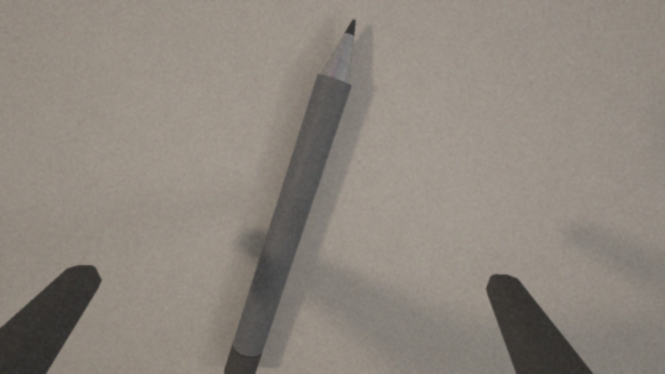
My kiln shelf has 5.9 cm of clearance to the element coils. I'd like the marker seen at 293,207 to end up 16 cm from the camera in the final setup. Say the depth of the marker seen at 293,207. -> 12.6 cm
